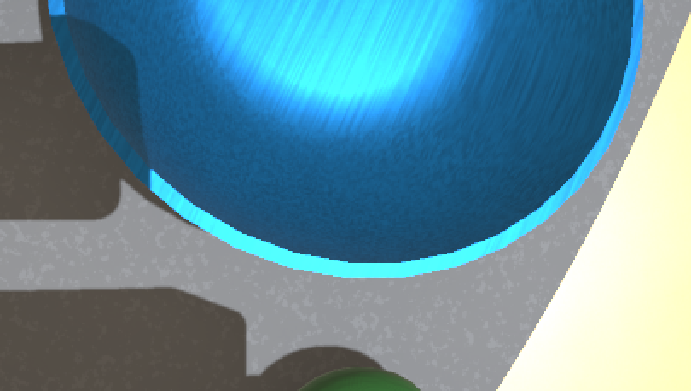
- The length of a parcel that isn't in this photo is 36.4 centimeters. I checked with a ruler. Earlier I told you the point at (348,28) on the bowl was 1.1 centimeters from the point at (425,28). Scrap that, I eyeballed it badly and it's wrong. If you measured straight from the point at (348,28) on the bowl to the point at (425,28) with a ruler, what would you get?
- approx. 2 centimeters
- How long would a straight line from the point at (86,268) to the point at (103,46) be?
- approx. 5.7 centimeters
